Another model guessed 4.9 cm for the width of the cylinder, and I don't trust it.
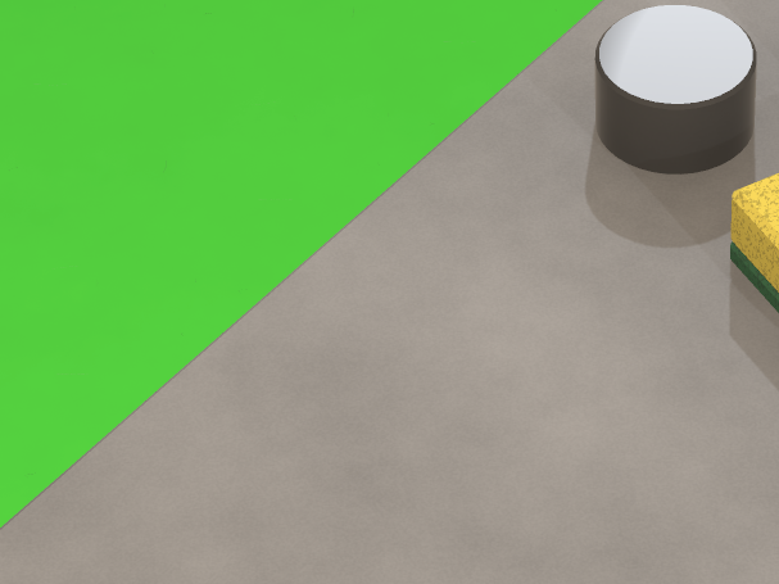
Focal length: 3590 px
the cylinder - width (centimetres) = 4.2
